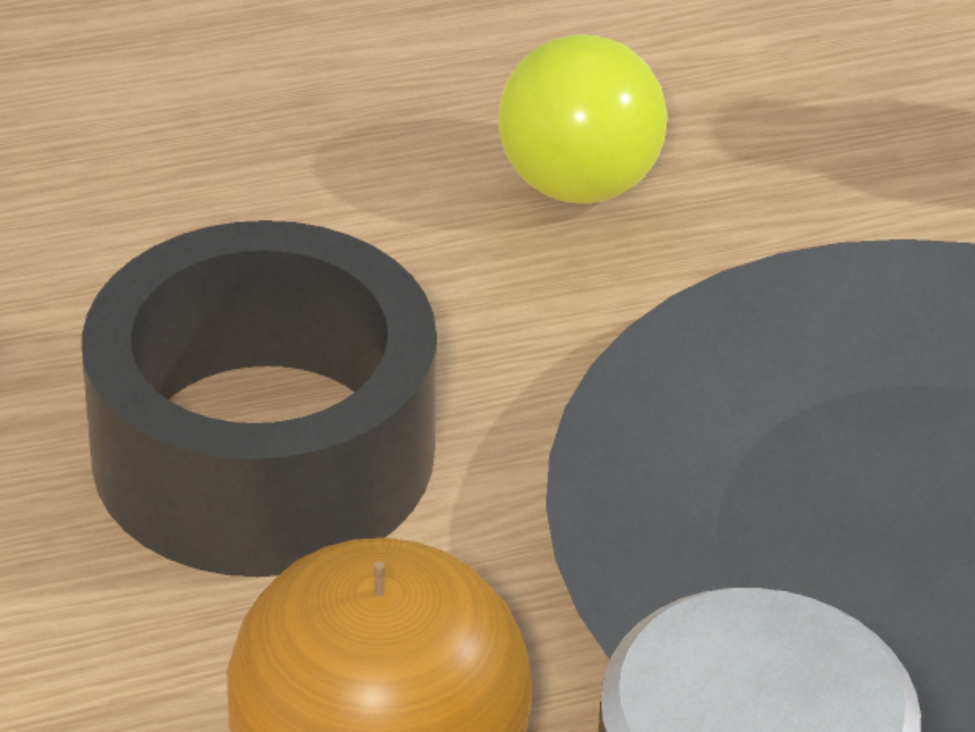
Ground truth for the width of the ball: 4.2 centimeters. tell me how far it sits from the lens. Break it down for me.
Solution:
Real size: about 4.2 cm (given)
Endpoints: (507, 156), (657, 81)
Apparent size = sqrt((657 - 507)^2 + (156 - 81)^2) = 168 px
Focal length: about 2880 px
Depth = focal length * real size / apparent size = 2880 * 4.2 / 168 = 72.0 cm
